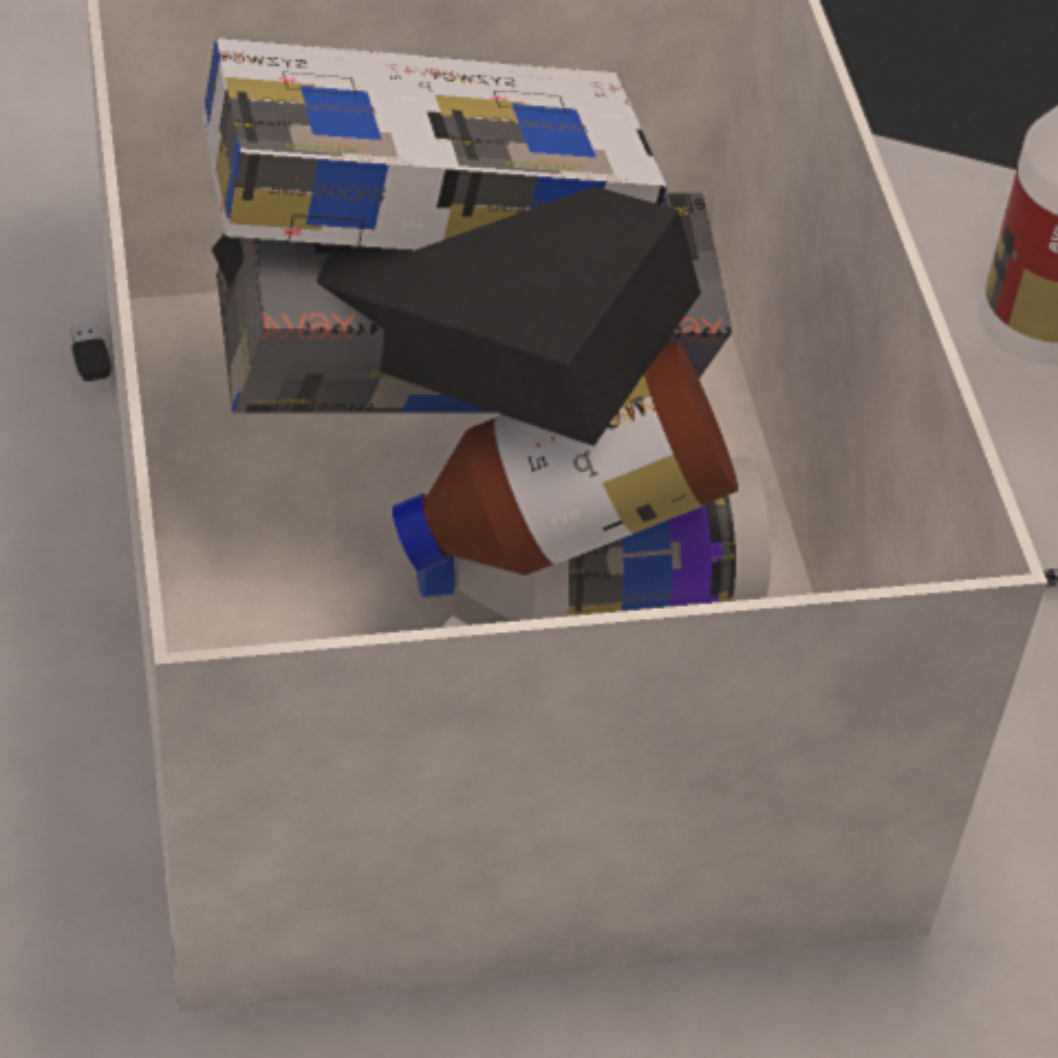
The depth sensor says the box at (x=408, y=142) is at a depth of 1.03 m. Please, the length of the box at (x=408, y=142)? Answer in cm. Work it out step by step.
Depth ≈ 103.0 cm, as given
Endpoints: (205, 135), (660, 173)
Size in pixels = √((660 − 205)² + (173 − 135)²) = 457 px
Focal length ≈ 2630 px
True size = depth × size in pixels / focal length = 103.0 × 457 / 2630 = 17.9 cm
